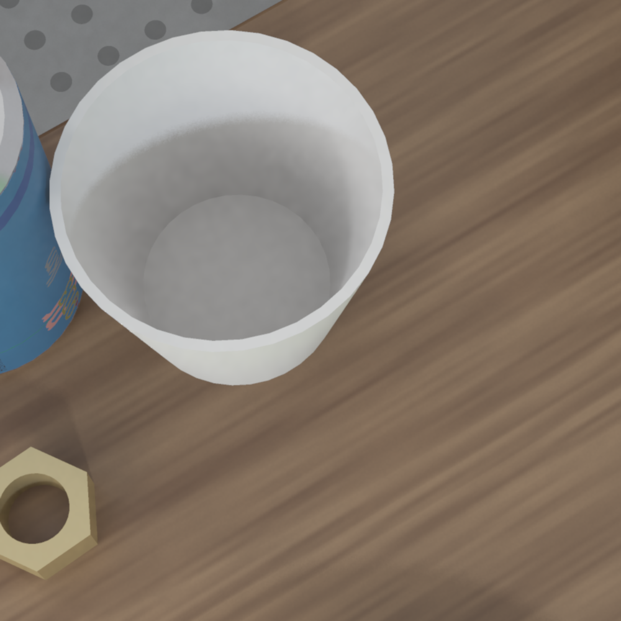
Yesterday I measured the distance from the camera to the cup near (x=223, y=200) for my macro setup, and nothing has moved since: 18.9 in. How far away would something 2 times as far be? 37.8 in.
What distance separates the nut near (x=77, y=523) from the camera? 17.4 in.
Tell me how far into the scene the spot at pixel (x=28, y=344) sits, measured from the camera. 17.9 in.
